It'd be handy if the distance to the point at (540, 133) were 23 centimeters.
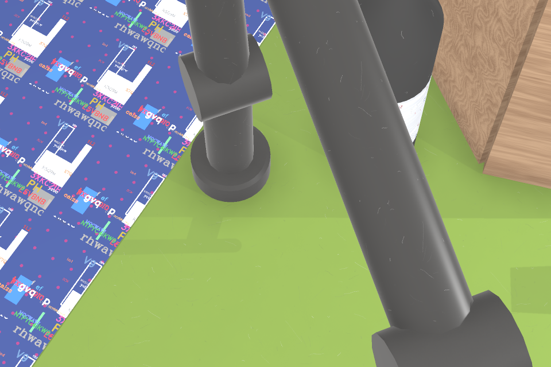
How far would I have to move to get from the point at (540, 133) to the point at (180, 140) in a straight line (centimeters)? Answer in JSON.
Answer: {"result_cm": 90.8}
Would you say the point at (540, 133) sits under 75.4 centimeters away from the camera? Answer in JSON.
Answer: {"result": false}
